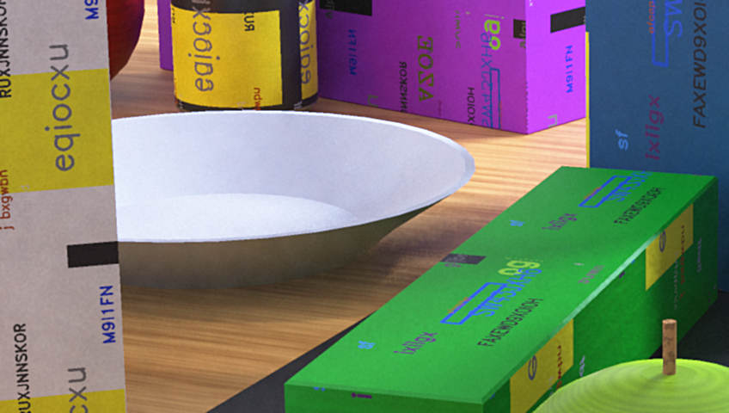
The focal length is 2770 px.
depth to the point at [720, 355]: 0.737 m
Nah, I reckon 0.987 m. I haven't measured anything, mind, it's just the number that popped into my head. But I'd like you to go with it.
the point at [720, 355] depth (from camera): 0.737 m
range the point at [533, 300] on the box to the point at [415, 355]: 0.05 m
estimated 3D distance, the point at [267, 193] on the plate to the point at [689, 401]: 0.402 m
